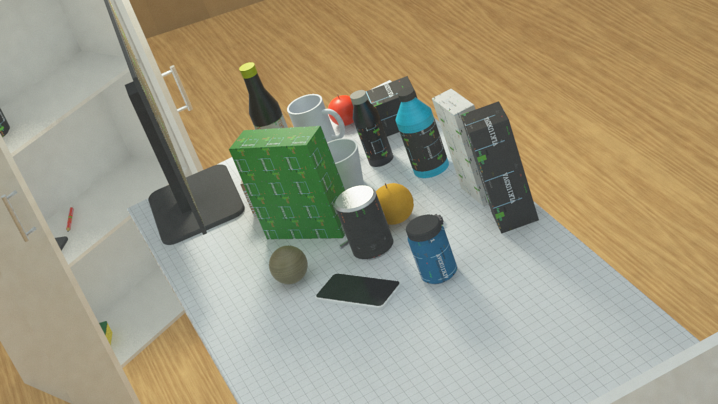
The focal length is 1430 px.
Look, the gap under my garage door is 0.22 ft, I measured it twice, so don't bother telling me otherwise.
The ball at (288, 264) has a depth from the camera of 7.9 ft.
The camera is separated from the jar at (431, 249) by 7.5 ft.
